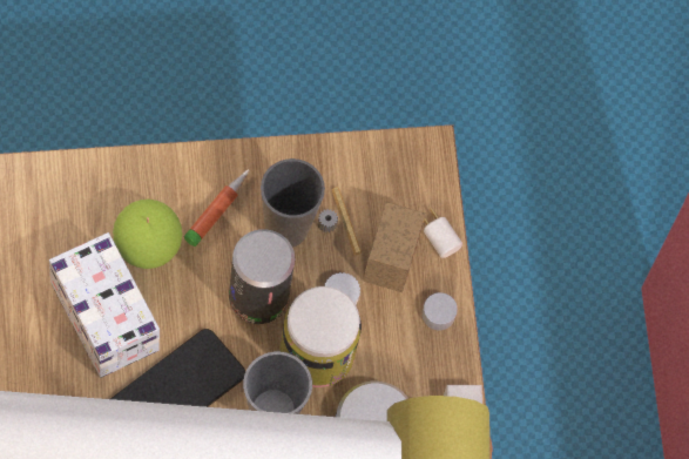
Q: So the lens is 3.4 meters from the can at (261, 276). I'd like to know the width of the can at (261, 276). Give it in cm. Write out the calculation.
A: Depth ≈ 340.0 cm (your figure)
Endpoints: (231, 273), (291, 280)
Apparent span = √((291 − 231)² + (280 − 273)²) = 60 px
Focal length ≈ 2810 px
True span = depth × apparent span ÷ focal length = 340.0 × 60 ÷ 2810 = 7.3 cm
